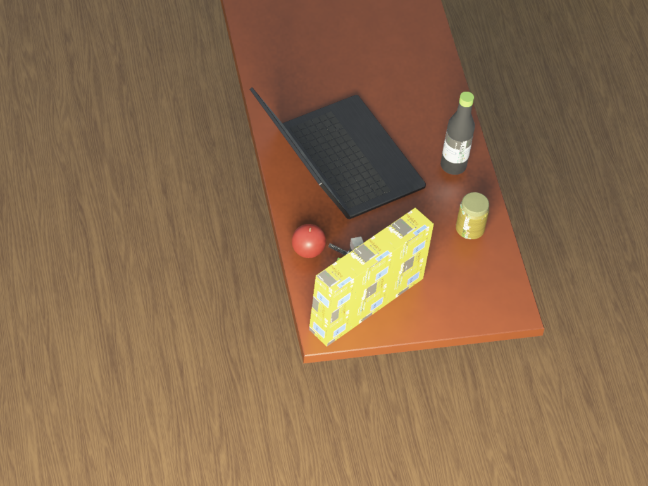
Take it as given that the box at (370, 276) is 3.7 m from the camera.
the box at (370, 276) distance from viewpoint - 3.7 m
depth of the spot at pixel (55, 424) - 4.3 m
